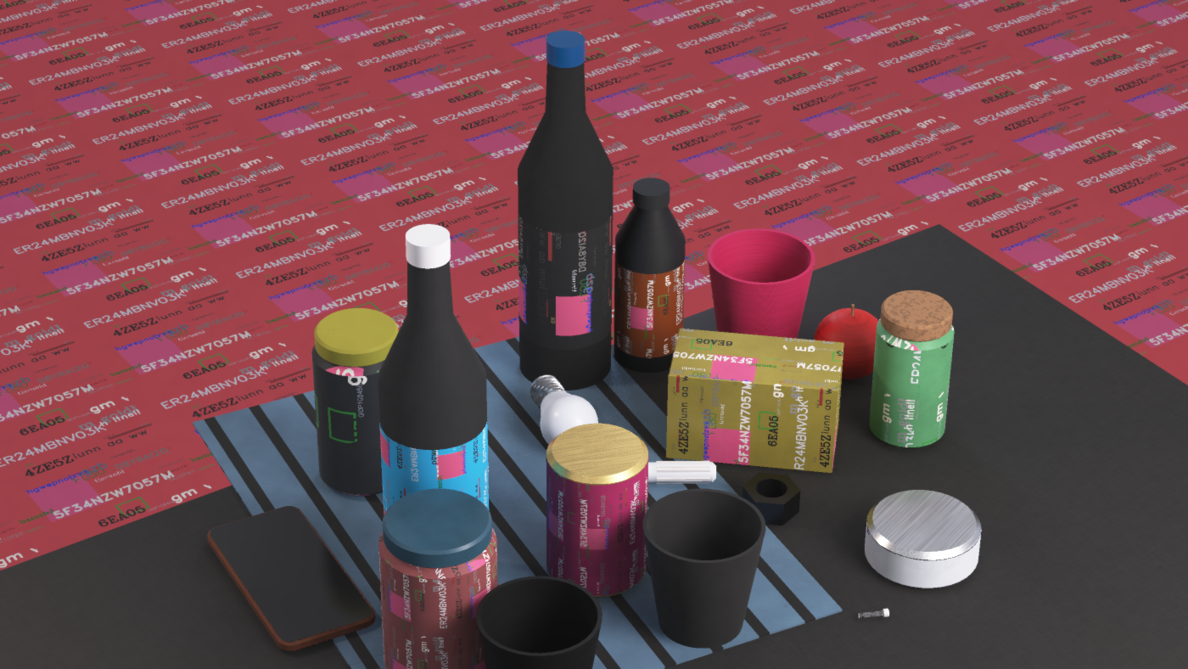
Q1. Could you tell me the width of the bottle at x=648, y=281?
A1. approximately 0.06 metres

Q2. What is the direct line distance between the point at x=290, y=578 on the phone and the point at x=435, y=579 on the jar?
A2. approximately 0.2 metres

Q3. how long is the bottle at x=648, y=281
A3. approximately 0.17 metres

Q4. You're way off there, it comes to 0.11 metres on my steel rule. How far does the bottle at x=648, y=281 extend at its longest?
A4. 0.11 metres

